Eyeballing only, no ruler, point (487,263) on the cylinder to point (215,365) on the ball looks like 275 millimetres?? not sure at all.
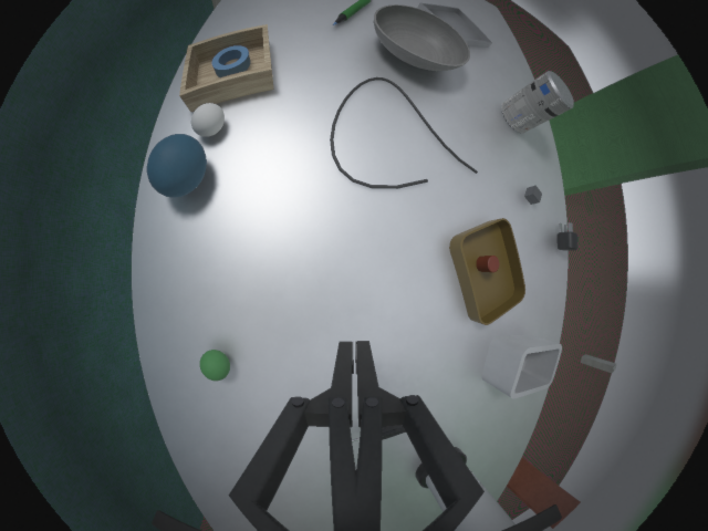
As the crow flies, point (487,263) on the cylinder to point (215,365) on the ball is 321 millimetres.
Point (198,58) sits 195 millimetres from the camera.
